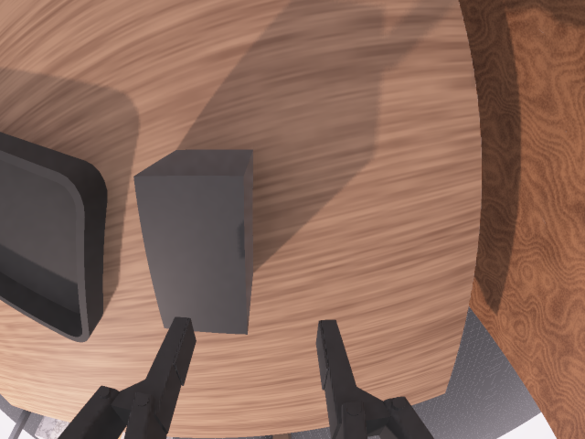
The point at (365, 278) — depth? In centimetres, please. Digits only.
21.1

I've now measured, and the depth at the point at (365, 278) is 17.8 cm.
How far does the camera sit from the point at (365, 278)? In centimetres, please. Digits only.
17.8

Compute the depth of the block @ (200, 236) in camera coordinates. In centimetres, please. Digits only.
10.3

